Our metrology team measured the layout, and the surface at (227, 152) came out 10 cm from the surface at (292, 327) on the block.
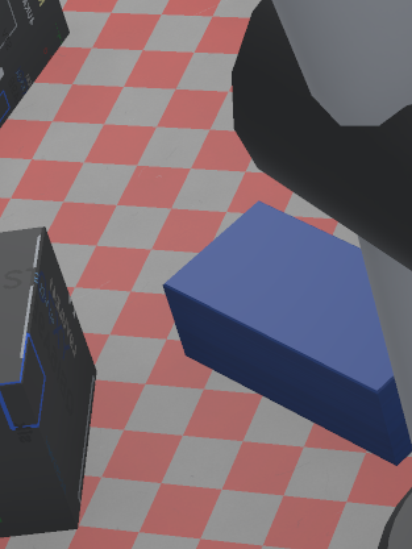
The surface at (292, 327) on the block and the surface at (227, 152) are 10 cm apart.
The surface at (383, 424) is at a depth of 66 cm.
